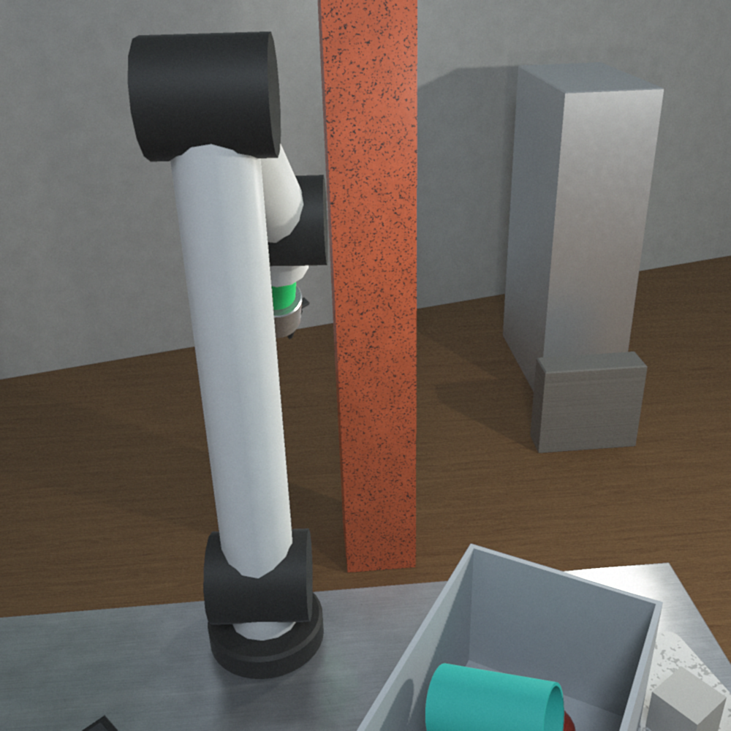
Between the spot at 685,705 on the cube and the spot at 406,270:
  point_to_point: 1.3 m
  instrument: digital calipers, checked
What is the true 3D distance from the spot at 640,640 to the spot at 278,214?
0.647 m.
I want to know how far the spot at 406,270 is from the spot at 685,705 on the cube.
1.3 m.
